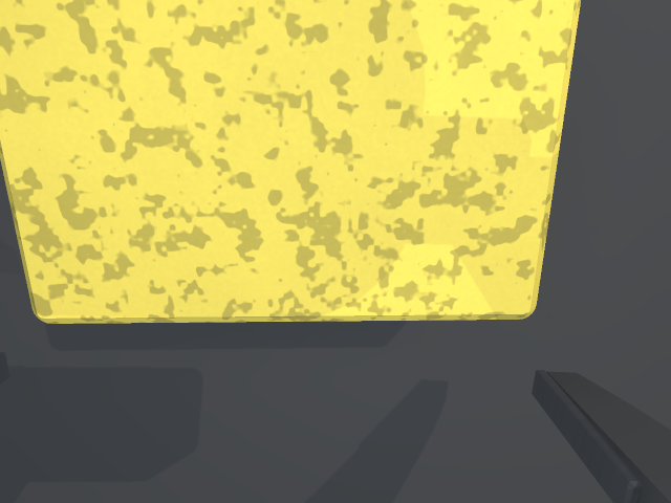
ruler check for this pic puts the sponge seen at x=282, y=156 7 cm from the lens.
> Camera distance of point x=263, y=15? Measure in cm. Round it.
6 cm.
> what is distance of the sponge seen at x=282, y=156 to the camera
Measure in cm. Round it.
From what you told me, 7 cm.
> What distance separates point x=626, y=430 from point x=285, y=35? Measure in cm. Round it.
It comes to 8 cm.
